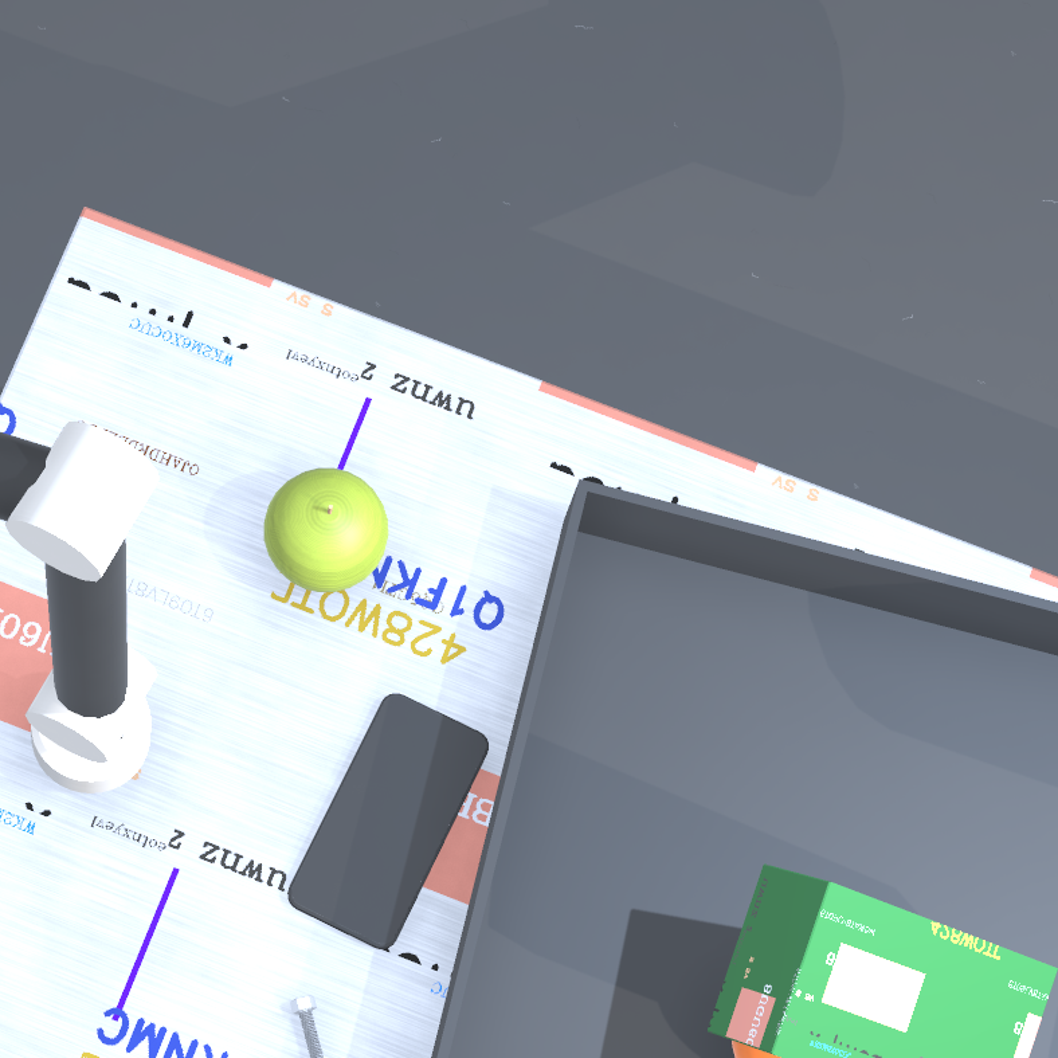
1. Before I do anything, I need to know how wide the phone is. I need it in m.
About 0.07 meters.
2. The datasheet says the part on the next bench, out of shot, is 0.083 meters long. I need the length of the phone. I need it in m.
About 0.14 meters.
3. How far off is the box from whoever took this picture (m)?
About 2.09 meters.
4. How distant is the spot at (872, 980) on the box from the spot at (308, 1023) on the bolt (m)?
About 0.32 meters.
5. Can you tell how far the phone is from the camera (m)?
About 2.24 meters.
